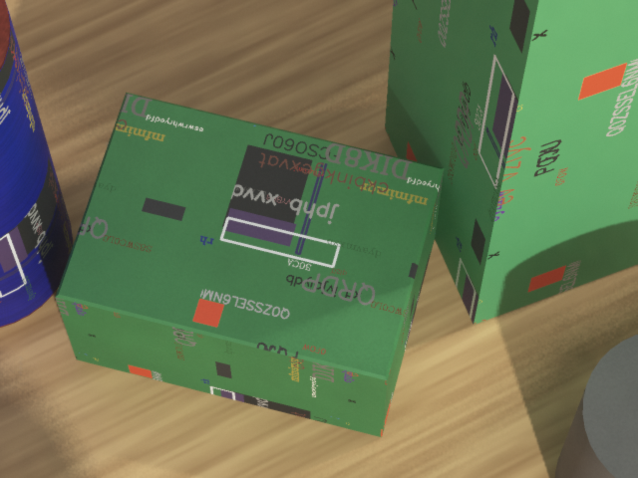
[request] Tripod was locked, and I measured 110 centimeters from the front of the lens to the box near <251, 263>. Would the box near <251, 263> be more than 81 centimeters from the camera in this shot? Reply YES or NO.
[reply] YES
